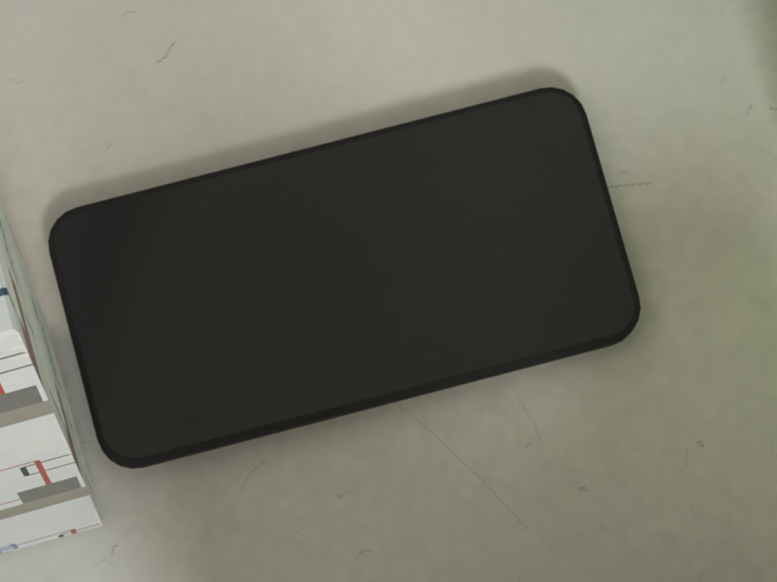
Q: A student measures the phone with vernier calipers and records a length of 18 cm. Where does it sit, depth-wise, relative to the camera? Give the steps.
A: Real span ≈ 18.0 cm (given)
Opposite edges: (73, 346), (612, 206)
Span in the image = √((612 − 73)² + (346 − 206)²) = 557 px
Focal length ≈ 3270 px
Depth = focal length × real span ÷ span in the image = 3270 × 18.0 ÷ 557 = 105.7 cm
